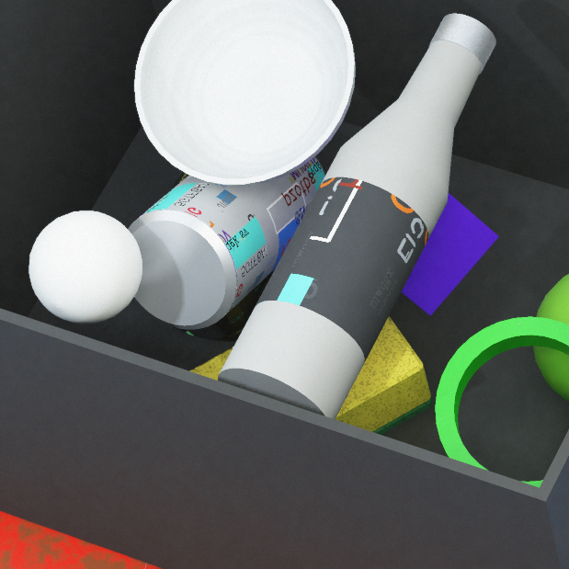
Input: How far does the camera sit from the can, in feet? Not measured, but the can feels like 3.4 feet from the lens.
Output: 6.1 feet
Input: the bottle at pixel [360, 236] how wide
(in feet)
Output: 0.2 feet
